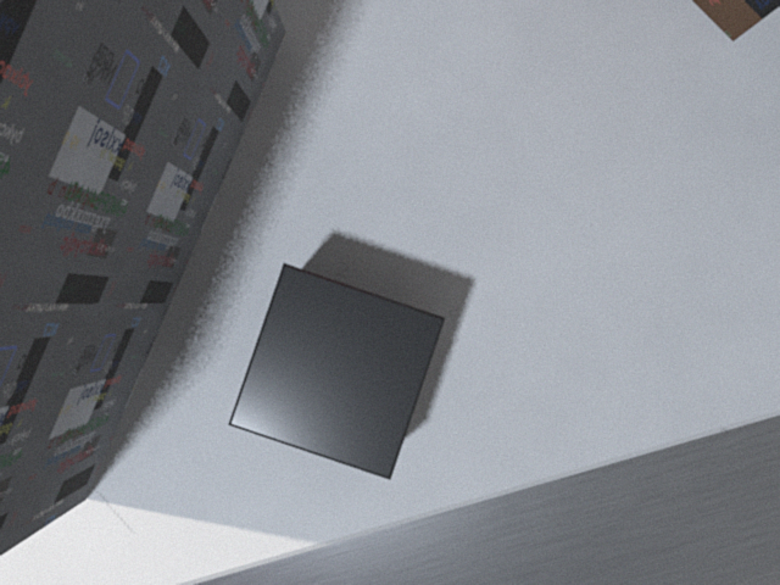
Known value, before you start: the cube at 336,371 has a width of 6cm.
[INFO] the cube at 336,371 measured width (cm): 6
